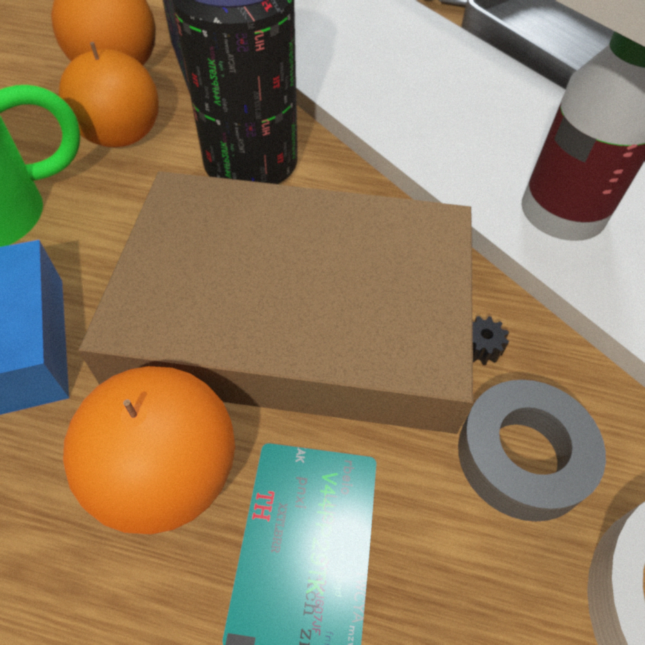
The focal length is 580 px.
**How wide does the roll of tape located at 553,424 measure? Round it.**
around 6 cm

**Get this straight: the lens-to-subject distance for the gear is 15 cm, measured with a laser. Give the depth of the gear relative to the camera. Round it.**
15 cm

